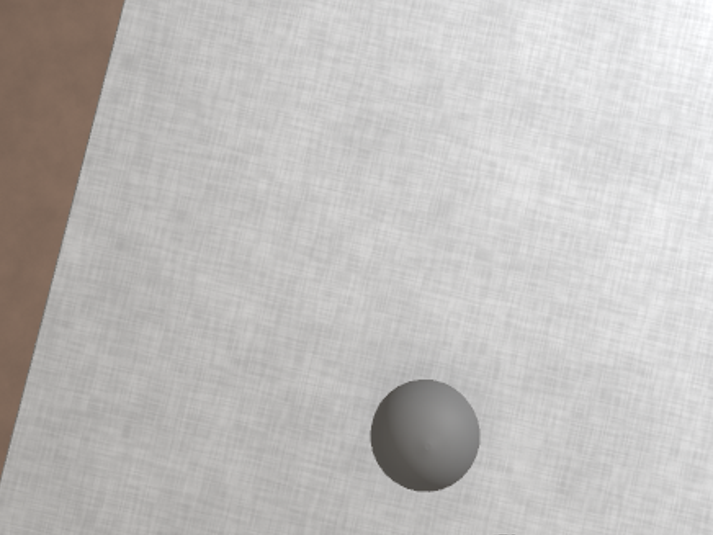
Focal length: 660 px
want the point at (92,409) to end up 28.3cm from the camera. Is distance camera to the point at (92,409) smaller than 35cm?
nope
